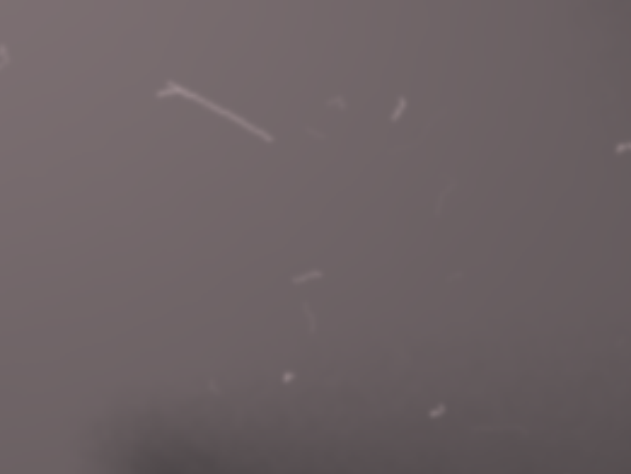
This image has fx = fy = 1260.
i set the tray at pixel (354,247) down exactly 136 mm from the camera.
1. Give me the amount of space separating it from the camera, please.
136 mm.
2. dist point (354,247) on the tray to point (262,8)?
About 28 mm.
